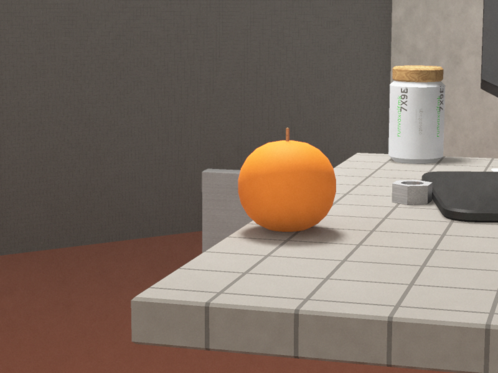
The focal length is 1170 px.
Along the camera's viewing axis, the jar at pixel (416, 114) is 126.9 cm out.
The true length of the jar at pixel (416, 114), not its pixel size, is 10.6 cm.
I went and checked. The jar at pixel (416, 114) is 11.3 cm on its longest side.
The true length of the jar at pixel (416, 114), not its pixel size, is 11.3 cm.
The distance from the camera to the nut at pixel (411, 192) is 109.5 cm.
